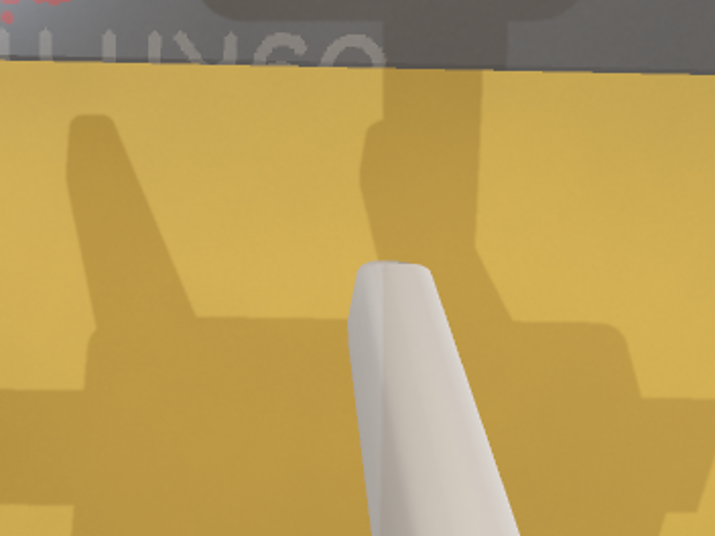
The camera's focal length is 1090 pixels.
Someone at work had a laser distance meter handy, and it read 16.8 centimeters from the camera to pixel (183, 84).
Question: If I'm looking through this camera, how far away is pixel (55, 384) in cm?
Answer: roughly 18.2 centimeters

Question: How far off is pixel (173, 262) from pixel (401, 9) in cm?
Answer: roughly 6.3 centimeters

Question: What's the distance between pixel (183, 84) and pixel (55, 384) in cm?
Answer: roughly 5.6 centimeters

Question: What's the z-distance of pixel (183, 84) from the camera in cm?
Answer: 16.8 centimeters

